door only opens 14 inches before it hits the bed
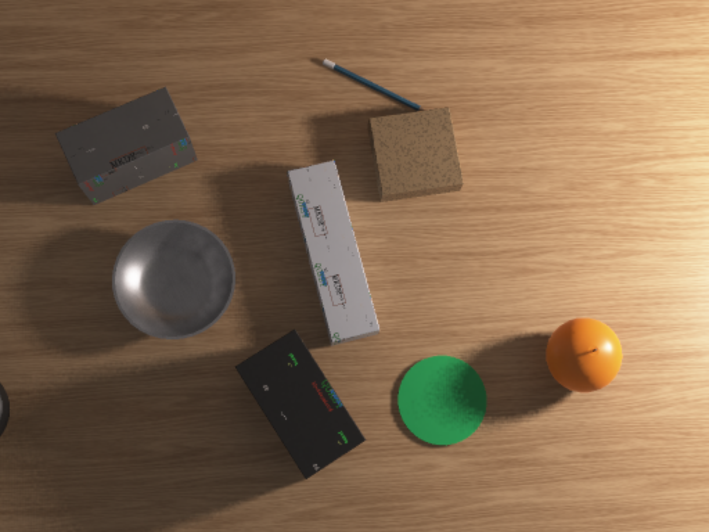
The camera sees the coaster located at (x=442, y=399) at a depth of 42 inches.
